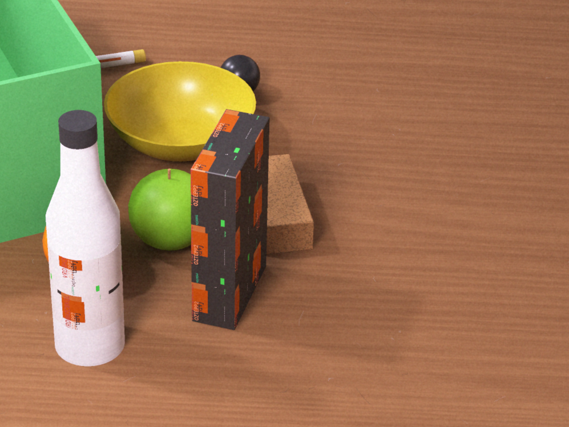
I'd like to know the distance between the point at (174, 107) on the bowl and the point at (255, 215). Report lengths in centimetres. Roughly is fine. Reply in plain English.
The segment joining the point at (174, 107) on the bowl and the point at (255, 215) has a length of 30 cm.
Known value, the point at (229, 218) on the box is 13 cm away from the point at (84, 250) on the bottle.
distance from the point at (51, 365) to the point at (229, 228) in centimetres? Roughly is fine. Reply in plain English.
The Euclidean distance from the point at (51, 365) to the point at (229, 228) measures 20 cm.
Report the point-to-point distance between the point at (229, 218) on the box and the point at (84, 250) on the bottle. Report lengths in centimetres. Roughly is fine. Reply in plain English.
The 3D distance between the point at (229, 218) on the box and the point at (84, 250) on the bottle comes to 13 cm.
